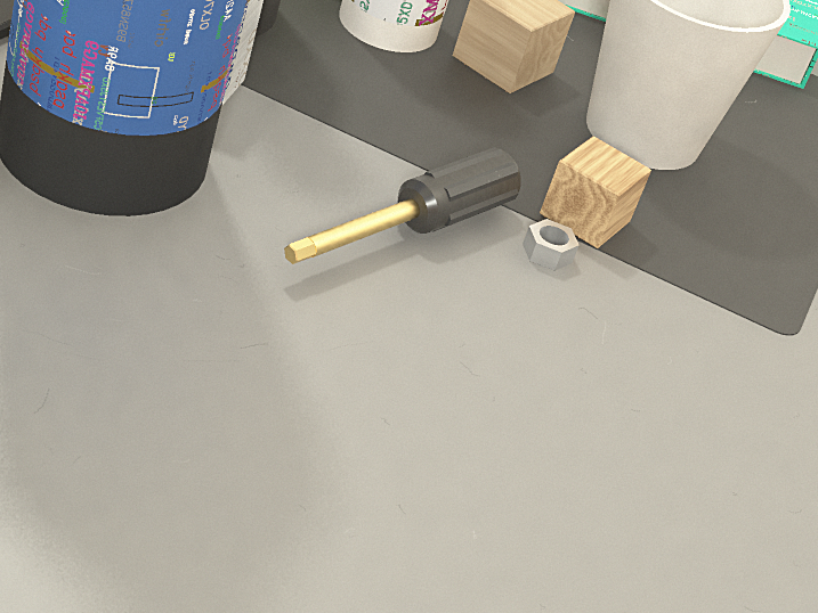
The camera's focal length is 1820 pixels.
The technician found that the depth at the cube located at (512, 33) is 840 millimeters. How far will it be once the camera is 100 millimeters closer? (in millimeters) 740 millimeters
